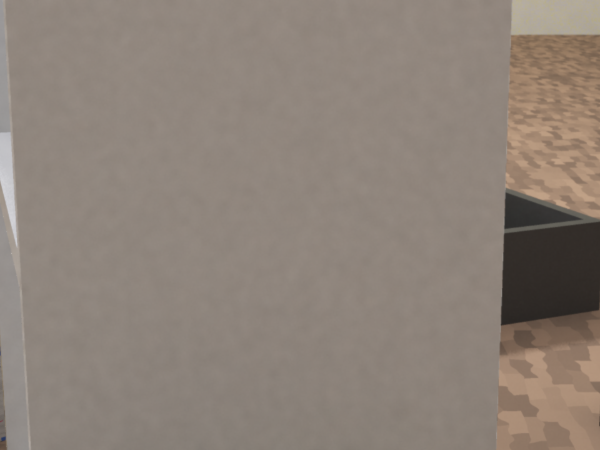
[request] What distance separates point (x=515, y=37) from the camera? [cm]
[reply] 334.3 centimetres
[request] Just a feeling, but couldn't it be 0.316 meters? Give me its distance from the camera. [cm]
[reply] 334.3 centimetres
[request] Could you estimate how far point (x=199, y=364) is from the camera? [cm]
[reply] 44.9 centimetres
